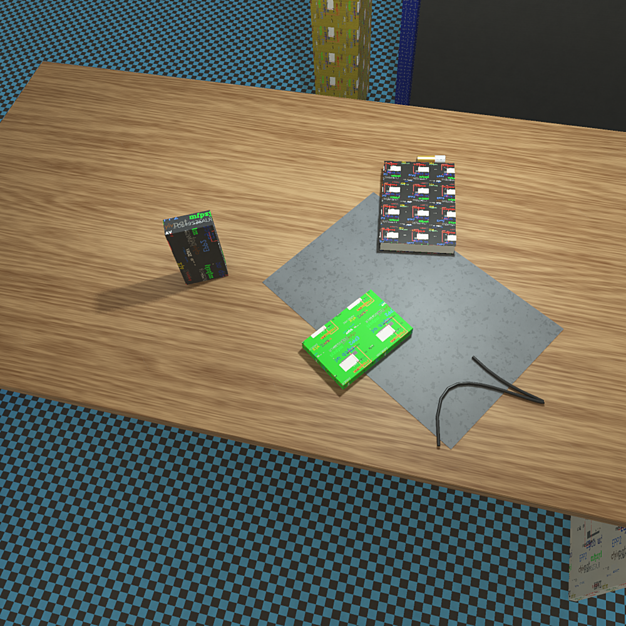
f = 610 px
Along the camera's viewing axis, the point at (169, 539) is 186 centimeters out.
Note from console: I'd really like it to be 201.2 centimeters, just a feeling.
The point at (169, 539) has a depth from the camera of 186 centimeters.
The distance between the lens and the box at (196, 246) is 120.7 centimeters.
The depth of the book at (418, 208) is 134 centimeters.
